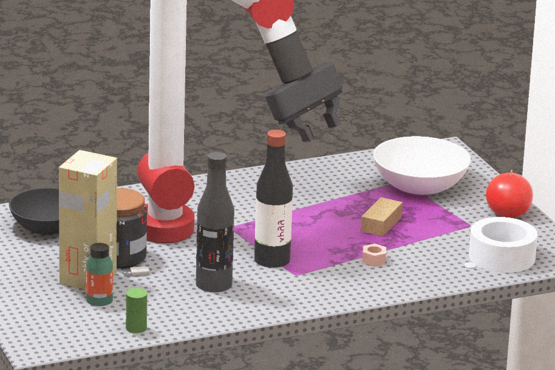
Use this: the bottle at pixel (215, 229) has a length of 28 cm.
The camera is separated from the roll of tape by 468 cm.
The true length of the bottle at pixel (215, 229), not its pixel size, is 28 cm.
